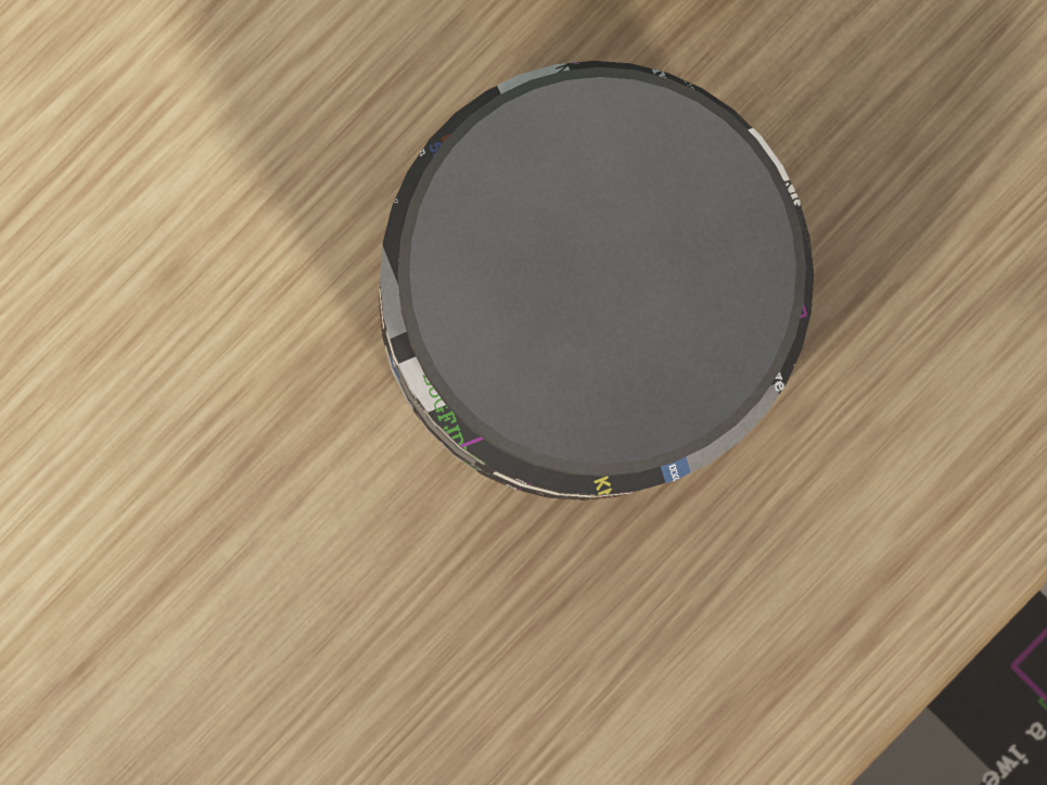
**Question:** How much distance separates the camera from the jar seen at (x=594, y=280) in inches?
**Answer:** 32.8 in.

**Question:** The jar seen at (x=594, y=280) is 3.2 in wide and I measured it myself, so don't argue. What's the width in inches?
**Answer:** 3.2 in.

